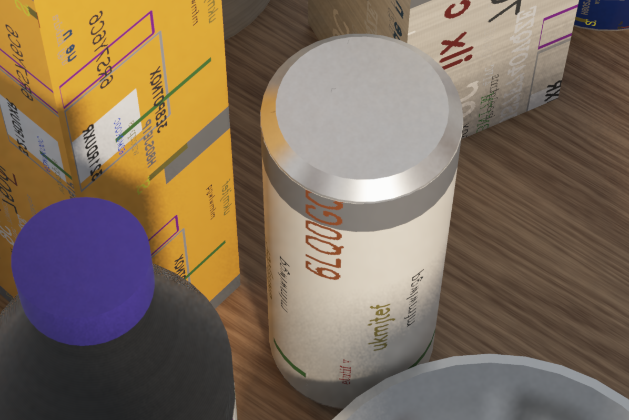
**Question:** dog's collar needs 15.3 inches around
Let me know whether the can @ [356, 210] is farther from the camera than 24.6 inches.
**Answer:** No.

